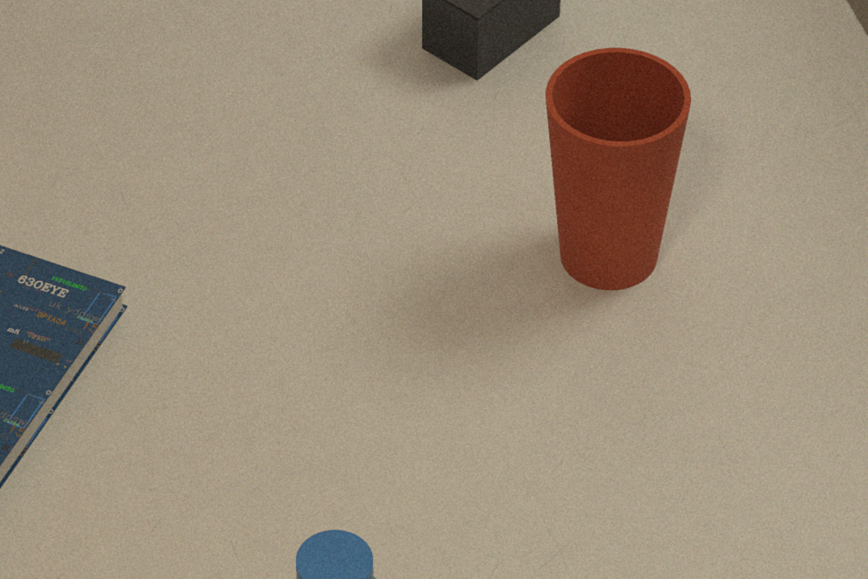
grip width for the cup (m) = 0.06
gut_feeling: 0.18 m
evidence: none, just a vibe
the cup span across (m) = 0.06
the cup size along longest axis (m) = 0.11
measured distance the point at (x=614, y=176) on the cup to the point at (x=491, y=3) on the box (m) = 0.18
